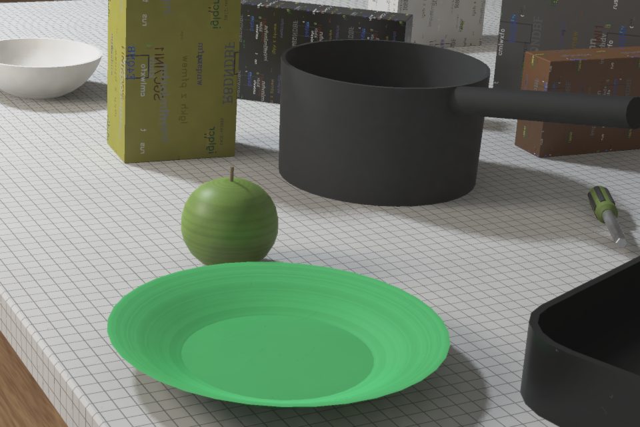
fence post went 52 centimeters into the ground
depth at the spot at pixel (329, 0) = 183.3 centimeters
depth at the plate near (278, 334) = 78.7 centimeters
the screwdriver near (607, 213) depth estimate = 100.6 centimeters
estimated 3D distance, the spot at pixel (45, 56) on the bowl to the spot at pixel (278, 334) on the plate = 63.9 centimeters
